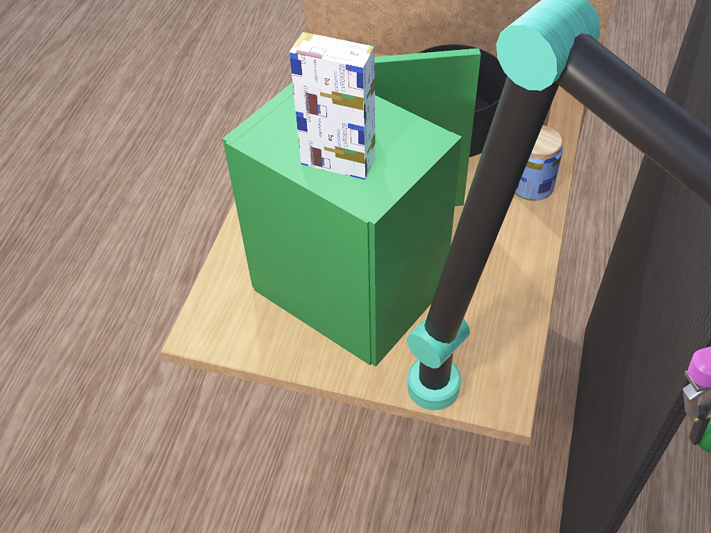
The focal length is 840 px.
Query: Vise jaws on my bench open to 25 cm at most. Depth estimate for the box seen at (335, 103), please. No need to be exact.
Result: About 101 cm
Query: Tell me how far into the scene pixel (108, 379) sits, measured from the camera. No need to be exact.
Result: About 231 cm
